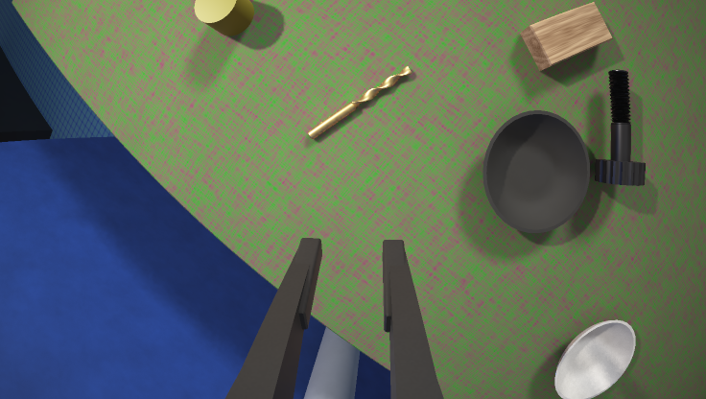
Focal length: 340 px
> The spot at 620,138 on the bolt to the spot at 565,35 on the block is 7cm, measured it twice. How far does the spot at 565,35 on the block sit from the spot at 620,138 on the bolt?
7cm.
